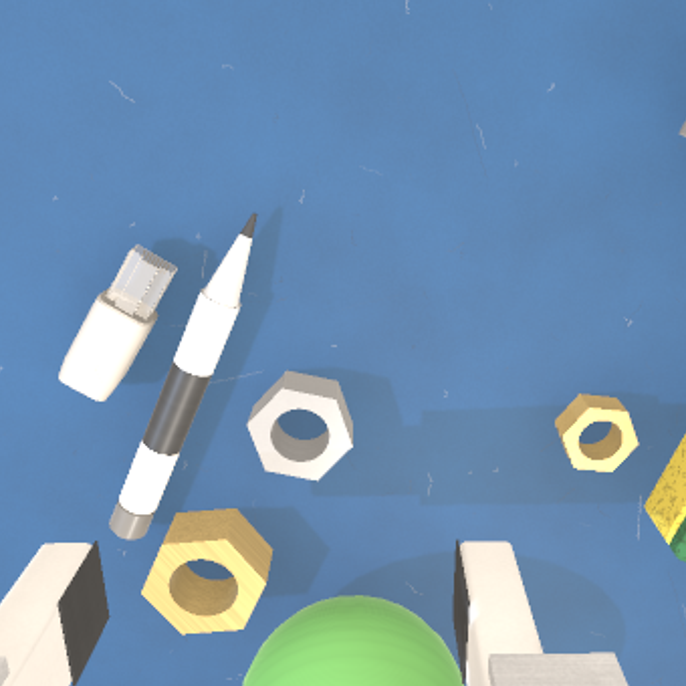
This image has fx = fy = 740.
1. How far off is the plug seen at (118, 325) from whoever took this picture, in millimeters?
Approximately 195 mm
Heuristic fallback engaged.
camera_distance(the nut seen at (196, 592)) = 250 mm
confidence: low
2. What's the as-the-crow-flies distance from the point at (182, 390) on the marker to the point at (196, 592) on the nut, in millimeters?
Approximately 70 mm
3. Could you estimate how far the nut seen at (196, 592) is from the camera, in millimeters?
Approximately 230 mm
